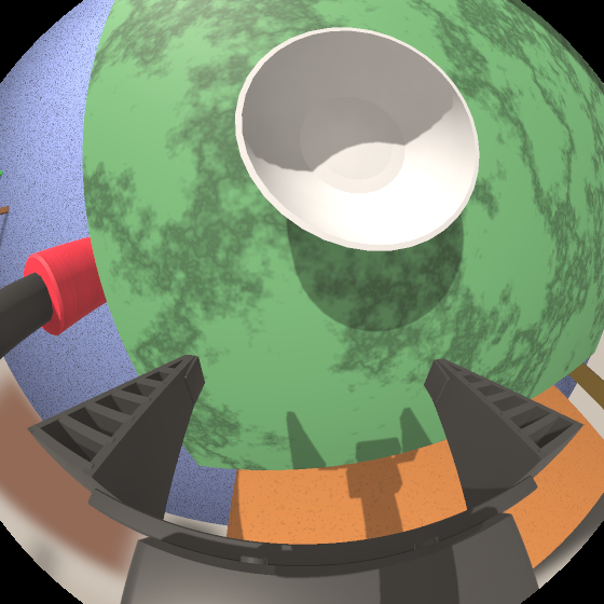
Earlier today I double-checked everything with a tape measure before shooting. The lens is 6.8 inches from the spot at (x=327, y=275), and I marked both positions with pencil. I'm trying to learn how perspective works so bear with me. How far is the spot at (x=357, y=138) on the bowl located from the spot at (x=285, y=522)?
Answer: I get 23.9 inches.
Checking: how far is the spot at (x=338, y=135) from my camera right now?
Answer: The camera is 5.1 inches from the spot at (x=338, y=135).
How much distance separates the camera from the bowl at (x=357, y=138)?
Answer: 5.1 inches from the camera.
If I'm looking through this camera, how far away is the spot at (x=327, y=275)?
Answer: That's 6.8 inches.
